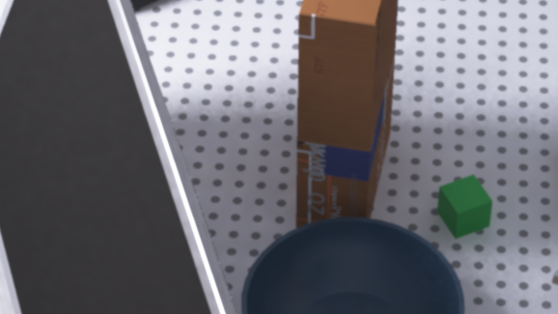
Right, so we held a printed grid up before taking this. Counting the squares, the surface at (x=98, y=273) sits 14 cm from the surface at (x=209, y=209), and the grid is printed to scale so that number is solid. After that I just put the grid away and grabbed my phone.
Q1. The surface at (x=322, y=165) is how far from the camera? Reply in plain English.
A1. 93 cm.

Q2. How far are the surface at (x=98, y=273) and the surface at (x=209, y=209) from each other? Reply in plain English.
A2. Using the given value, 14 cm.

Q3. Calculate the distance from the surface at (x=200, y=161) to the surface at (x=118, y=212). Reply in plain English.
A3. 16.8 cm

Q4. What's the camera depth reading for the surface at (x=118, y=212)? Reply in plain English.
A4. That's 82.6 cm.

